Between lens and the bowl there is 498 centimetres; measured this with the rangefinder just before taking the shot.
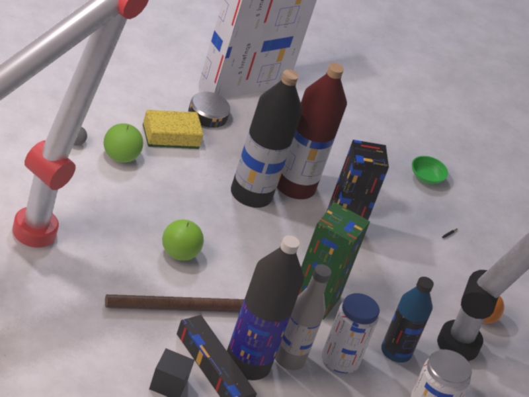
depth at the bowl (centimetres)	498
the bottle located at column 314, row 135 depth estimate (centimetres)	463
